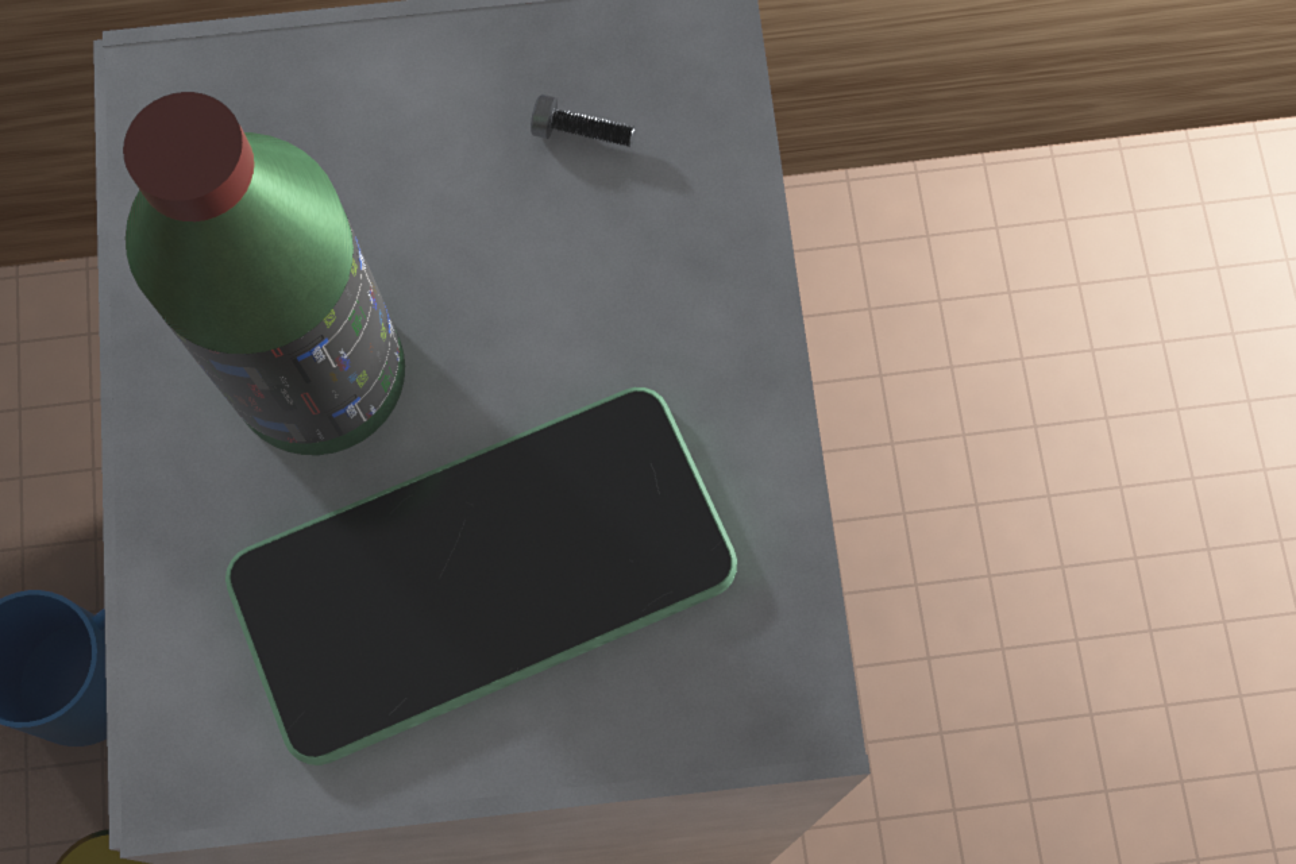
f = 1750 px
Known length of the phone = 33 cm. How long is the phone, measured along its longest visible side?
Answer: 33 cm
